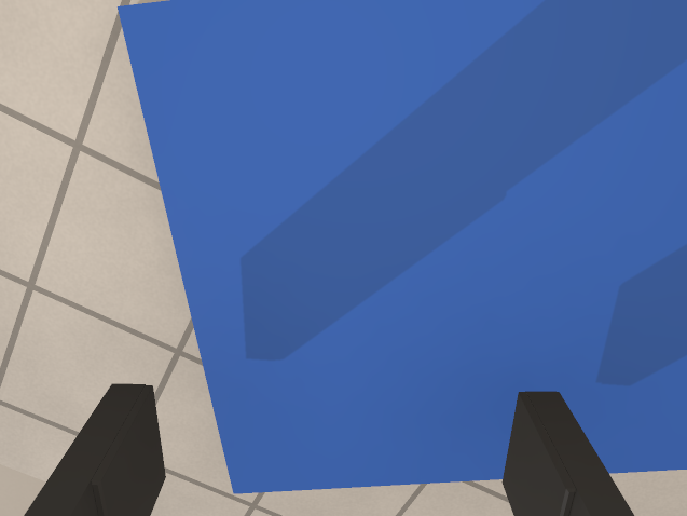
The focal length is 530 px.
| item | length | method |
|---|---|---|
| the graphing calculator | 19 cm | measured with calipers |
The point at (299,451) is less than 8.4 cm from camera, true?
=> no
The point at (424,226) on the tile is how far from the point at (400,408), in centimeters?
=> approximately 4.4 cm
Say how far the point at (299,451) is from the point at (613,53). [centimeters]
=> approximately 10.4 cm
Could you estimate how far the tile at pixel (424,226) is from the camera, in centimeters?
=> approximately 10.3 cm
